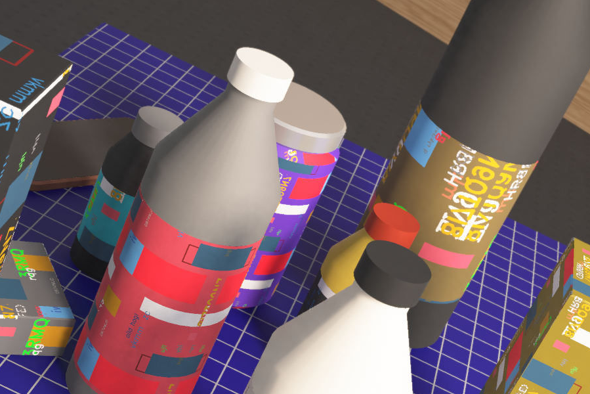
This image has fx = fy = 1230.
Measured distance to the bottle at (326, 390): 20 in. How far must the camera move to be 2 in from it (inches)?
It works out to 18 in.
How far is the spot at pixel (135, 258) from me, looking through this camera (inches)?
24.6 in from the camera.
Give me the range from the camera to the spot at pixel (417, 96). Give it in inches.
The camera is 123.3 in from the spot at pixel (417, 96).
